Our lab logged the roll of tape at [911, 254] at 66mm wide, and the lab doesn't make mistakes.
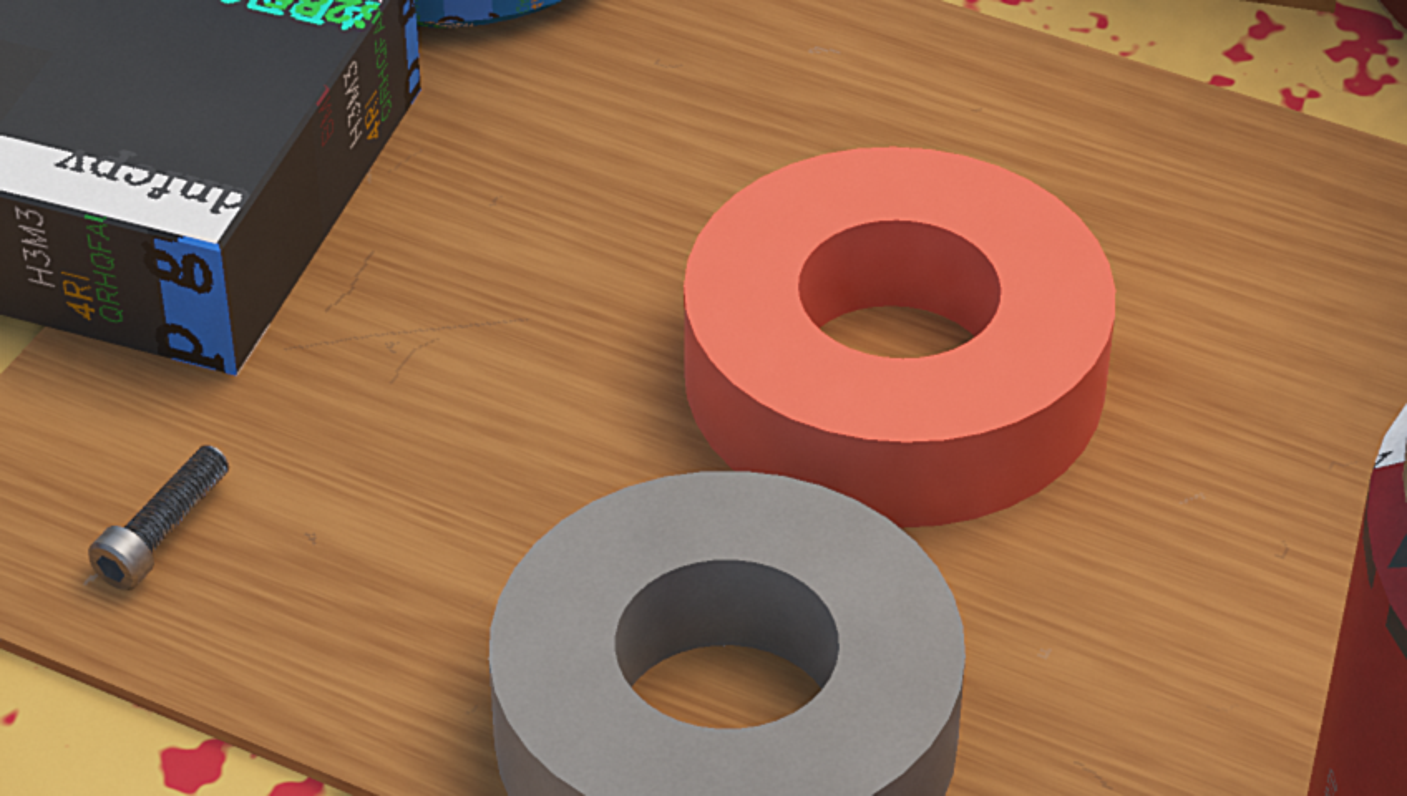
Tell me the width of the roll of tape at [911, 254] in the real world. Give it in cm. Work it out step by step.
Physical size = 6.6 cm (your figure)
So the width is 6.6 cm.
